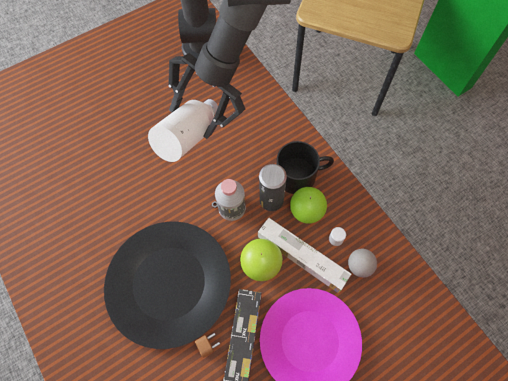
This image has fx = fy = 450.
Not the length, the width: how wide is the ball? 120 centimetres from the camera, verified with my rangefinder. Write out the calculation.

Depth = 120.0 cm (your figure)
Edges: (348, 263), (376, 263)
Size in the image = 376 − 348 = 28 px
Actual size = depth × size in the image / focal length = 120.0 × 28 / 450 = 7.5 cm
